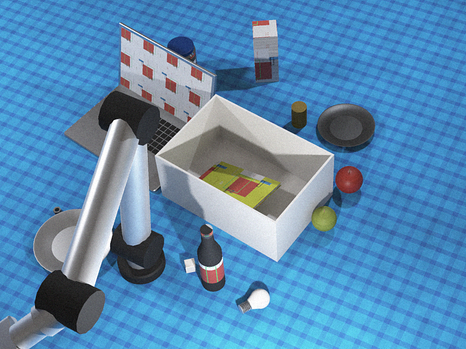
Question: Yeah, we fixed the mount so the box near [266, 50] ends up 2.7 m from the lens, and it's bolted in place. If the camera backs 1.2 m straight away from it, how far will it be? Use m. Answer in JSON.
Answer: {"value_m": 3.9}

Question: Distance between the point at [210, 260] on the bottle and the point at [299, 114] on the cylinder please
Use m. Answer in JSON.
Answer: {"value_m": 0.58}

